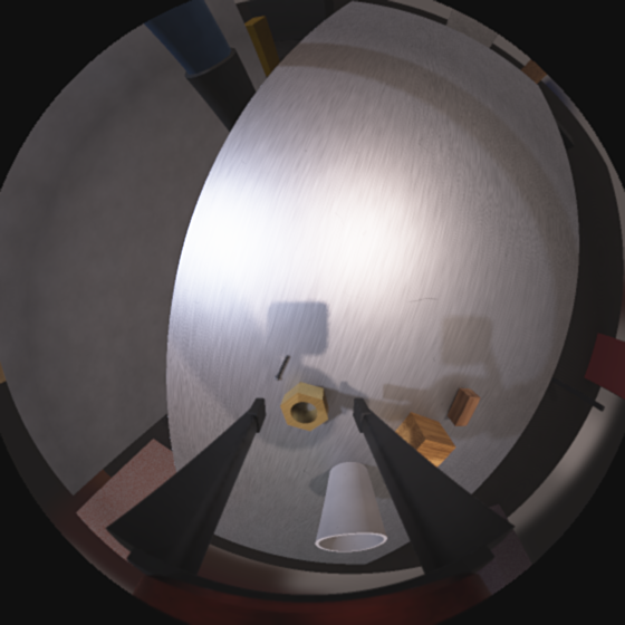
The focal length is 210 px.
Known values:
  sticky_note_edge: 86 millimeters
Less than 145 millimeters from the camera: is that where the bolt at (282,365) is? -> No
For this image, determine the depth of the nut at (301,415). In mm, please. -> 182 millimeters
